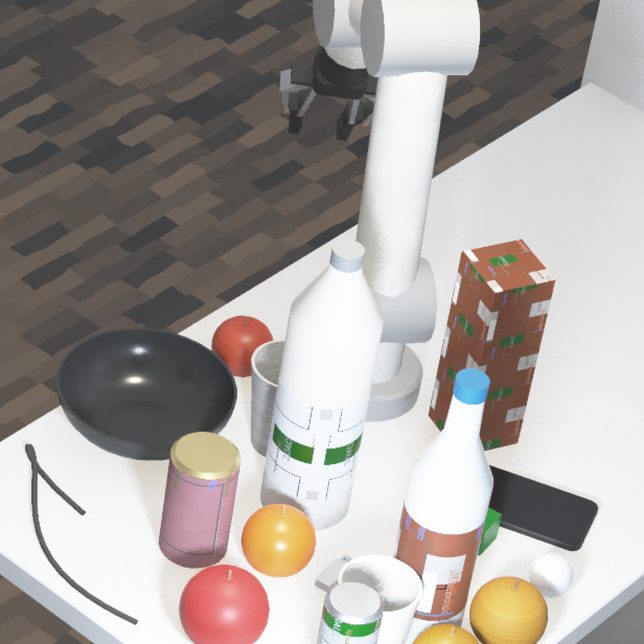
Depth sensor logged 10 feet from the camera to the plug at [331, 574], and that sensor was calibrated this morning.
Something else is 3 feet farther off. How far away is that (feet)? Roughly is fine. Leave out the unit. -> 13
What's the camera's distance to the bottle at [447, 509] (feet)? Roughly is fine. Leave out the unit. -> 9
